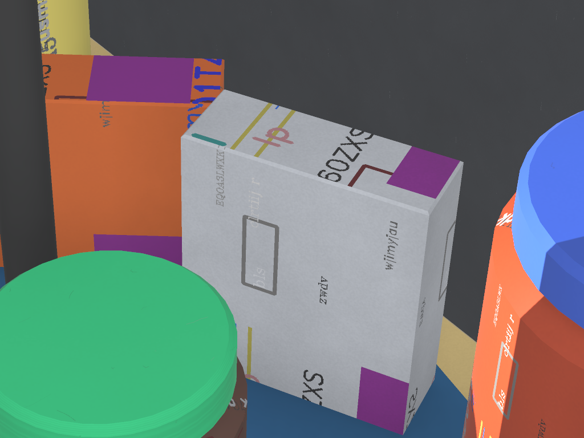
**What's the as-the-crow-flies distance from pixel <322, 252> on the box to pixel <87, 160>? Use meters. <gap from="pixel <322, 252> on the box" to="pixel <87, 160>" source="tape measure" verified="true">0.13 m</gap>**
0.13 m

